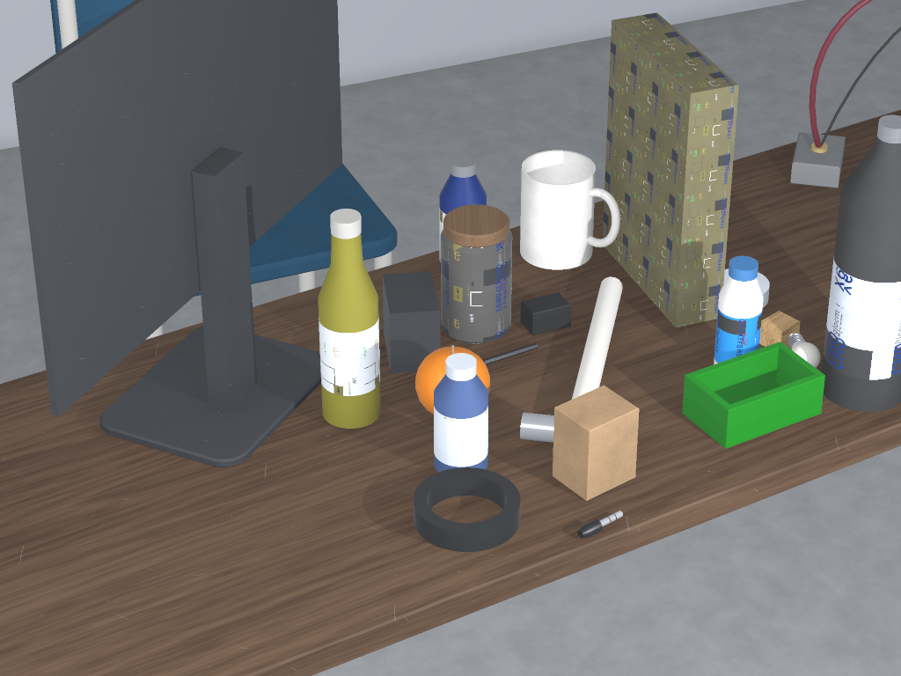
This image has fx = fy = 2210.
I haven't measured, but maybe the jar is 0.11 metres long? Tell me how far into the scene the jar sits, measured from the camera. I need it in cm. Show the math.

Actual size ≈ 14.9 cm
Edges: (476, 204), (476, 343)
Apparent size = 343 - 204 = 139 px
Depth = focal length · actual size / apparent size = 2210 · 14.9 / 139 = 236.9 cm
